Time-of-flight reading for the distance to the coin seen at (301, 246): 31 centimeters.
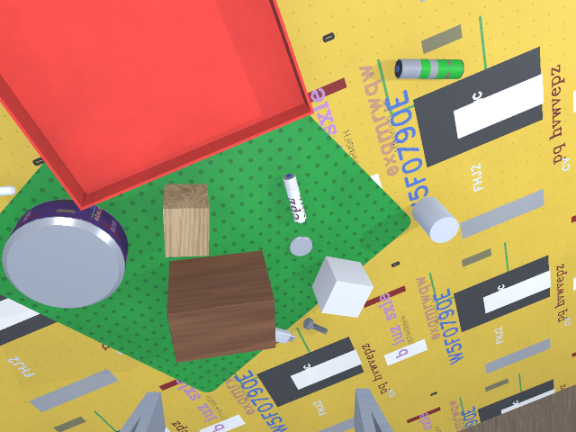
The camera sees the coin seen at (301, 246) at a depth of 31 centimeters.
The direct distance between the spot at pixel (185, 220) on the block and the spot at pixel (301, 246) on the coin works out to 8.9 centimeters.
